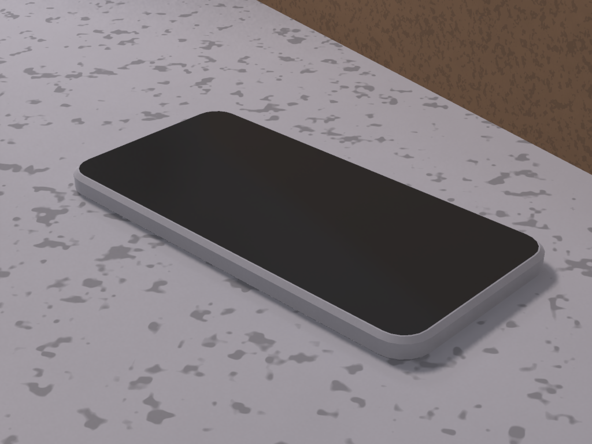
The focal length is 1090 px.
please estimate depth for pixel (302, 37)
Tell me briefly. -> I'd say 50.8 cm.
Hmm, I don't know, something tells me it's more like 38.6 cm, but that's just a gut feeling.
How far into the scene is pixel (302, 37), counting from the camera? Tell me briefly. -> That's 50.8 cm.
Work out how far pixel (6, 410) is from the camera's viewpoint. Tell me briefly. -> About 27.6 cm from the camera.
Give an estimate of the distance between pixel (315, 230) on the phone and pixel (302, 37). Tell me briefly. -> ~19.2 cm
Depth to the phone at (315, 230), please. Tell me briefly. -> I'd estimate 33.7 cm.
